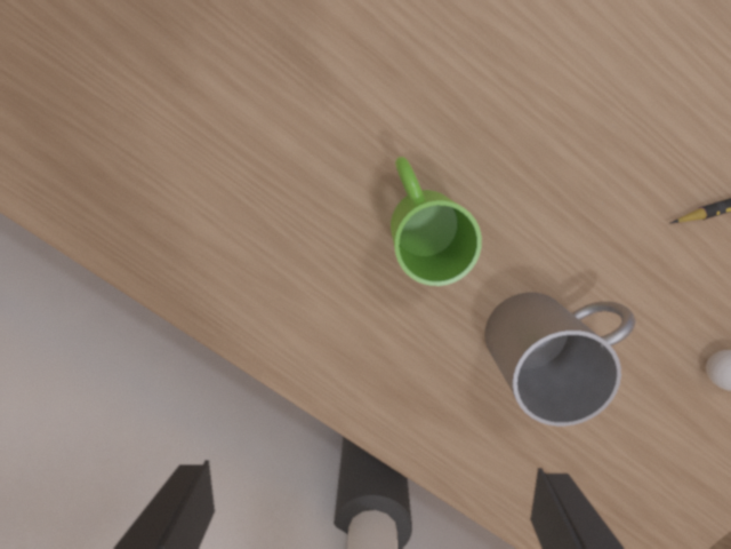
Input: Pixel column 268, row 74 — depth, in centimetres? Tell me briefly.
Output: Pixel column 268, row 74 sits about 38.5cm away.
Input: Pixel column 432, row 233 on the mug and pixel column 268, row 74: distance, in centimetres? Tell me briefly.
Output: It's about 20.4cm.
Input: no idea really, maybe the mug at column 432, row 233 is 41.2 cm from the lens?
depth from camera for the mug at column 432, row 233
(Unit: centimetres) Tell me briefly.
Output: Depth: 41.7cm.
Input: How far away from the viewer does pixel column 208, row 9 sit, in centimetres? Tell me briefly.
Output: It's roughly 37.2cm from the lens.
